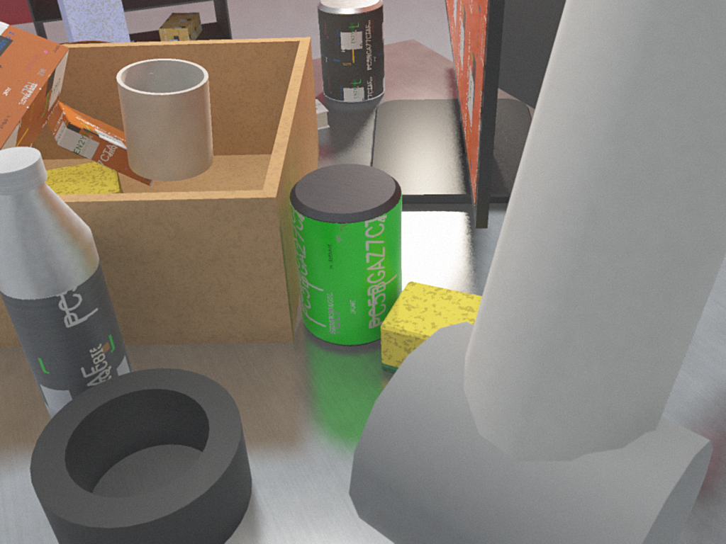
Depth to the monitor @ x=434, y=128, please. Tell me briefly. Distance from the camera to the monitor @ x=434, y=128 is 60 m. That 60 m doesn't fit this picture. I'd estimate 0.787 m.
